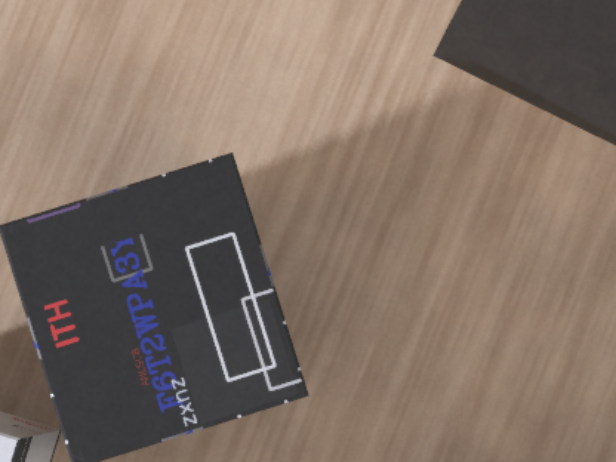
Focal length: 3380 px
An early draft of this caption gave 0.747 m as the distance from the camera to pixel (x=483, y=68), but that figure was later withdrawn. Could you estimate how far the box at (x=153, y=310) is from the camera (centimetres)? 95.3cm
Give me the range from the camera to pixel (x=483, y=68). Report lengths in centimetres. 99.1cm
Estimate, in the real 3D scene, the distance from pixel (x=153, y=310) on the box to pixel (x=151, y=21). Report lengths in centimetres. 22.5cm
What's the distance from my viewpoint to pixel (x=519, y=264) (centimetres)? 115.5cm
